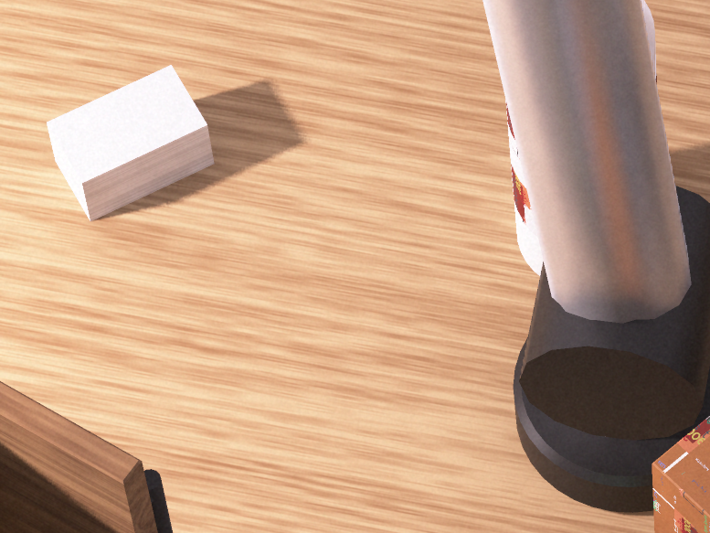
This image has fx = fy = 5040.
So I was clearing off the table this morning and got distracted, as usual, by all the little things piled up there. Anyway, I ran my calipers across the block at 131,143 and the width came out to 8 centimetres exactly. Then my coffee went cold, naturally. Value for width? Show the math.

True size ≈ 8.0 cm (given)
So the width is 8.0 cm.
